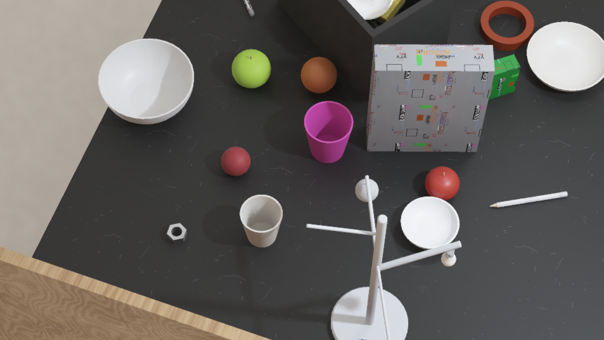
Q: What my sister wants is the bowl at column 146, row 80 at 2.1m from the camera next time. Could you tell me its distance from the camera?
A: 2.86m
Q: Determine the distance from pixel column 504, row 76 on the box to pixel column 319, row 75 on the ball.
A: 0.36m
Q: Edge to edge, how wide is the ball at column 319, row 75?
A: 0.07m
